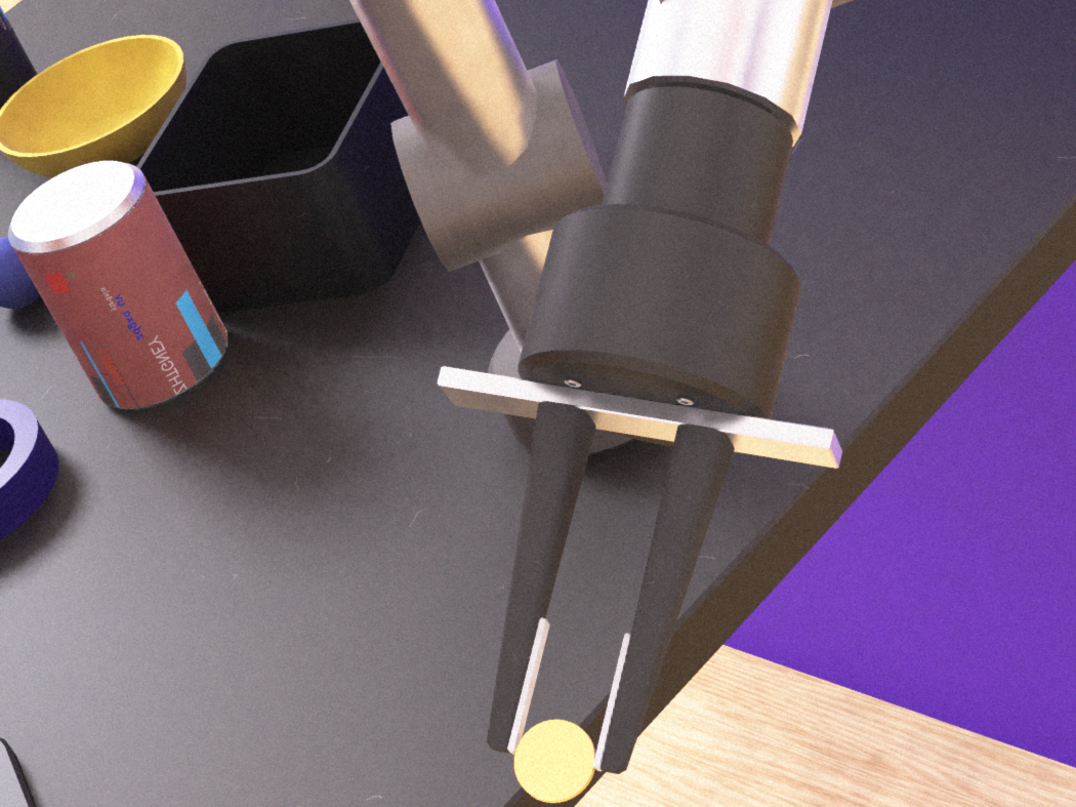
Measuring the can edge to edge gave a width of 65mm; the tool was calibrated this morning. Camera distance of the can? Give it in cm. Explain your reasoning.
True size ≈ 6.5 cm (as stated)
Edges: (57, 322), (183, 249)
Size in the image = √((183 - 57)² + (322 - 249)²) = 146 px
Focal length ≈ 2900 px
Distance from the camera = focal length × true size / size in the image = 2900 × 6.5 / 146 = 129.1 cm
